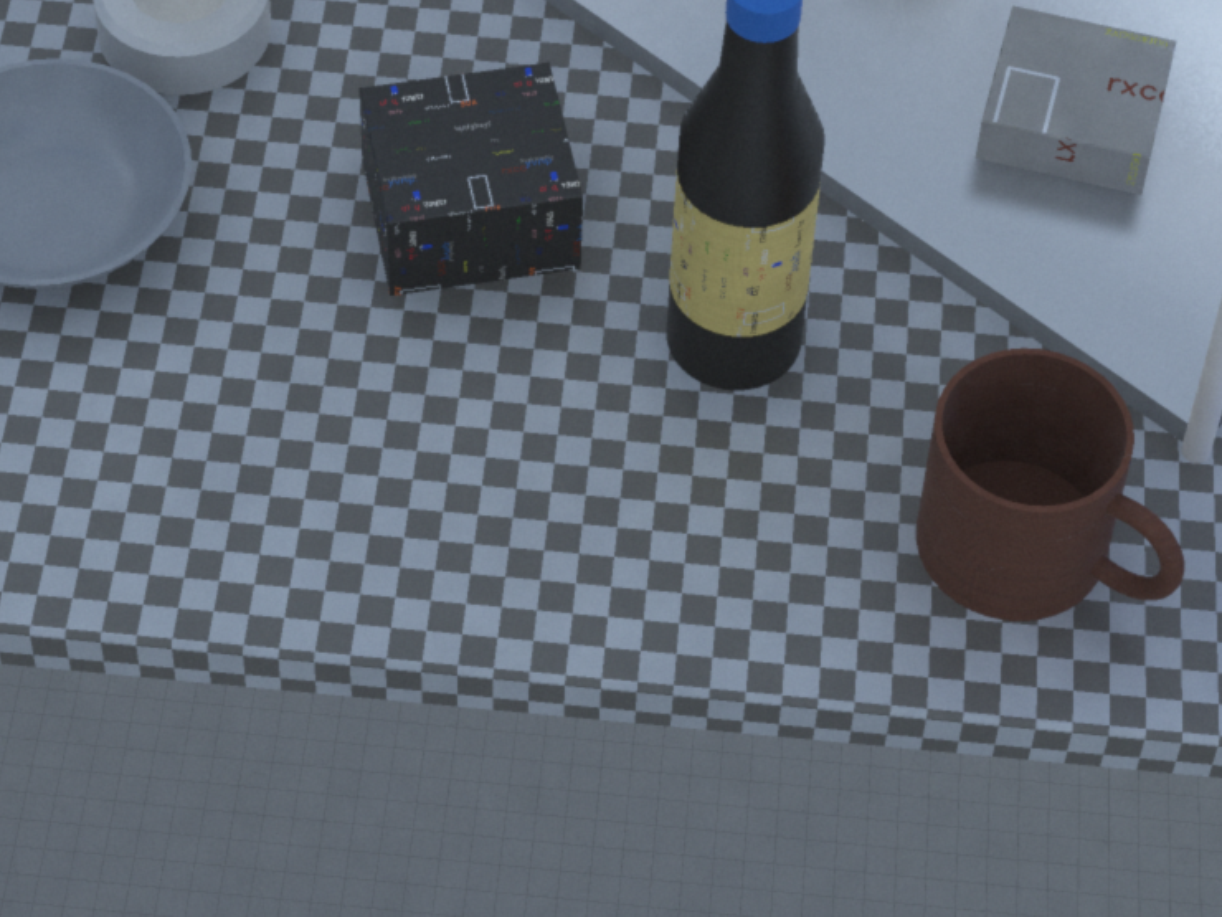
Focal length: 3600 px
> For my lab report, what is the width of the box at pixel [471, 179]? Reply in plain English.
0.09 metres
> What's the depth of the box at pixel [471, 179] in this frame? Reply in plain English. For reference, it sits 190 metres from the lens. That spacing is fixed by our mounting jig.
About 1.57 metres, going by the photo. Is 190 metres a typo?
